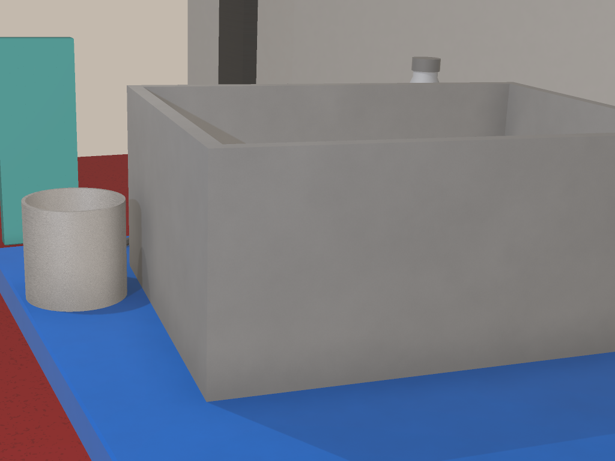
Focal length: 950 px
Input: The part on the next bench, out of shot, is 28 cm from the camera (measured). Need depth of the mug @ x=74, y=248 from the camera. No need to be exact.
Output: 76 cm
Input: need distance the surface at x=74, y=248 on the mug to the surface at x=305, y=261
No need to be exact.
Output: 23 cm
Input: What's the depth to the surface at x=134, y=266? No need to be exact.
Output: 87 cm
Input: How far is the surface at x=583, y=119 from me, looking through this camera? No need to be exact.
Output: 86 cm
